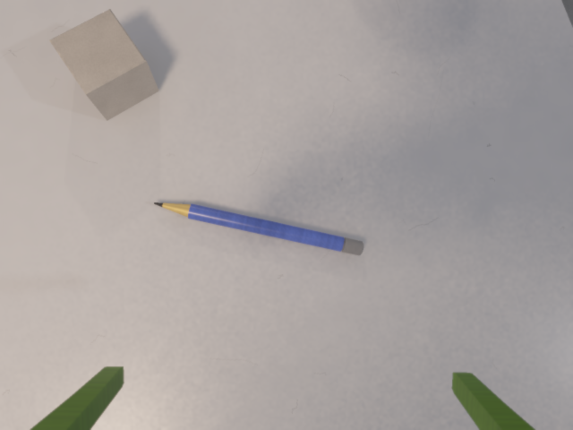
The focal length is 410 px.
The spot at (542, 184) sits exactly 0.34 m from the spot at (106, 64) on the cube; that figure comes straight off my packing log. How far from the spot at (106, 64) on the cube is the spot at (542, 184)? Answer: 0.34 m
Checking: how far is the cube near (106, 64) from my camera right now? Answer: 0.266 m
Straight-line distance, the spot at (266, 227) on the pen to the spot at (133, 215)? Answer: 0.096 m
